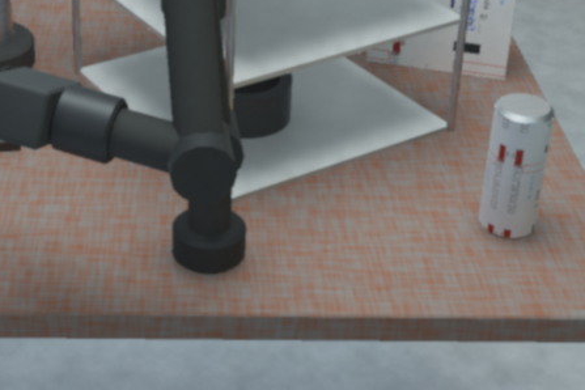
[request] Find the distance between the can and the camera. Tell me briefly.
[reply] The camera is separated from the can by 1150mm.
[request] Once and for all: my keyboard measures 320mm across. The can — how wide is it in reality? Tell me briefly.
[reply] The span of the can from edge to edge is 51mm.
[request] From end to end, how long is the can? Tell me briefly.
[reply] The span of the can along its longest direction is 139mm.
